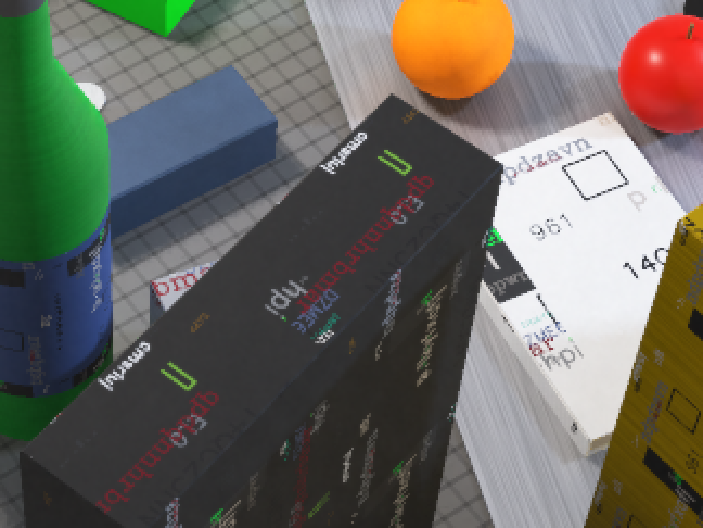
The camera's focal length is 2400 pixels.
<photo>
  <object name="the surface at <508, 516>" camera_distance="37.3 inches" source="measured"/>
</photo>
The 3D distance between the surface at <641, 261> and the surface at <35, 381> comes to 10.3 inches.
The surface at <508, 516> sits 37.3 inches from the camera.
